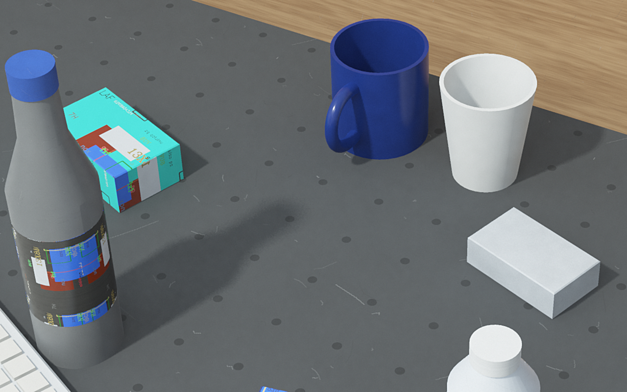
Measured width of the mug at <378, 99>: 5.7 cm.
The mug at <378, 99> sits 94.6 cm from the camera.
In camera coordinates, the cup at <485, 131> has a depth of 91.1 cm.
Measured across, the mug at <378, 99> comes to 5.7 cm.
